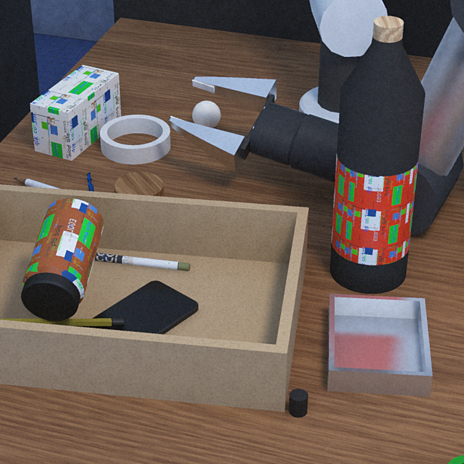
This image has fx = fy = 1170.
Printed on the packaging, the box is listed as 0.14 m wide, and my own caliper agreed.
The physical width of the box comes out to 0.14 m.
